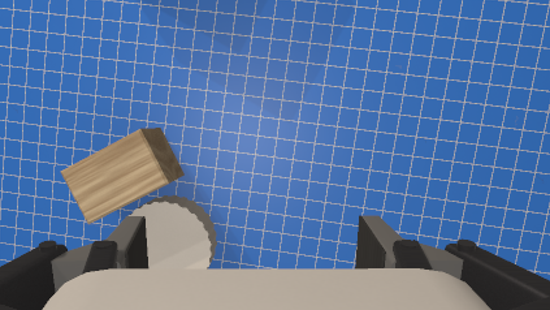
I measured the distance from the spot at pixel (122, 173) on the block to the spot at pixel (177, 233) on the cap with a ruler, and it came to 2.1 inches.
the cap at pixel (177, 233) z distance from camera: 11.6 inches
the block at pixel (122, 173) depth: 10.6 inches
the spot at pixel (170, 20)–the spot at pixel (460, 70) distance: 7.3 inches
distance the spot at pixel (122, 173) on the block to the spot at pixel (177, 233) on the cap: 2.1 inches
